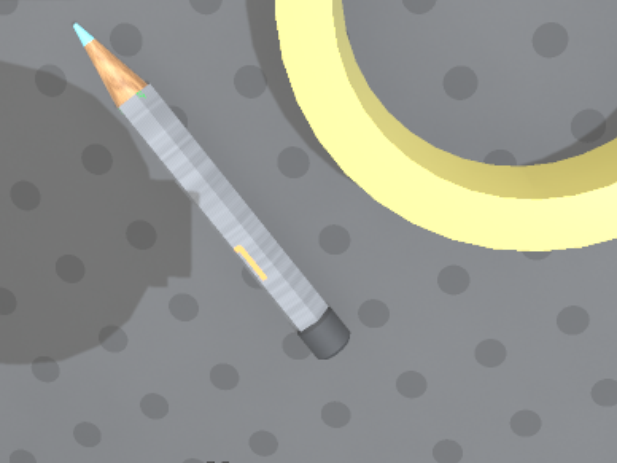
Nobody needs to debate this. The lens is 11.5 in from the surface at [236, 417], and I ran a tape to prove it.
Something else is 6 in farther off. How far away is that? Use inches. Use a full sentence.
That would be 17.5 in.
